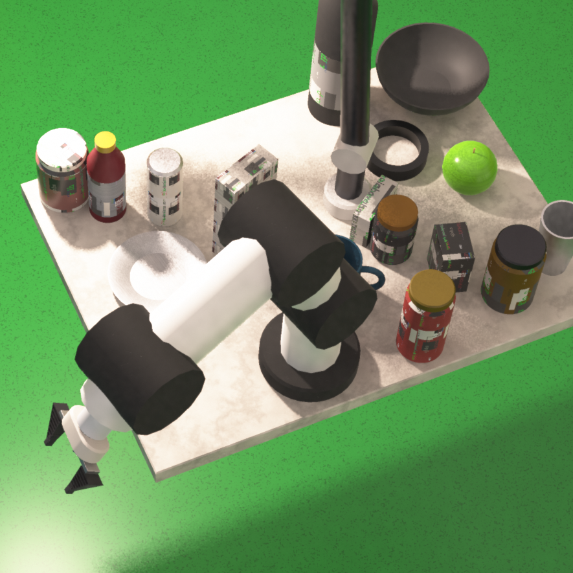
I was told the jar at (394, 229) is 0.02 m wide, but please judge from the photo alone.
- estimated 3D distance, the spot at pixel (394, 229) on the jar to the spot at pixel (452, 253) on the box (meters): 0.09
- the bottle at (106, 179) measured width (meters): 0.05
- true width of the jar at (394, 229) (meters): 0.06
